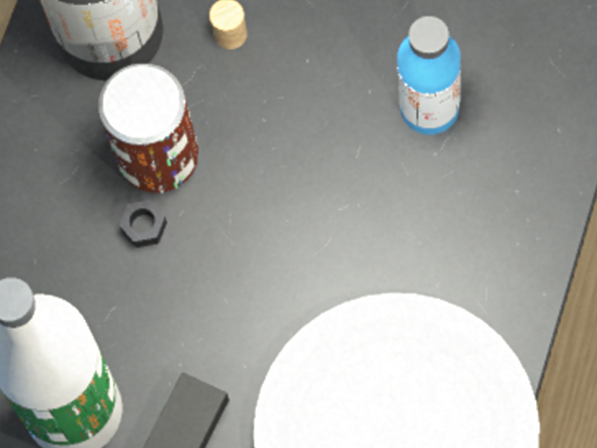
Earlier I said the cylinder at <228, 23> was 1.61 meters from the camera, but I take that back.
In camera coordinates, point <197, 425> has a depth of 1.91 meters.
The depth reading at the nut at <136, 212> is 1.98 meters.
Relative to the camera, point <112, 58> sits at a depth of 1.99 meters.
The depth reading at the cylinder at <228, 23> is 2 meters.
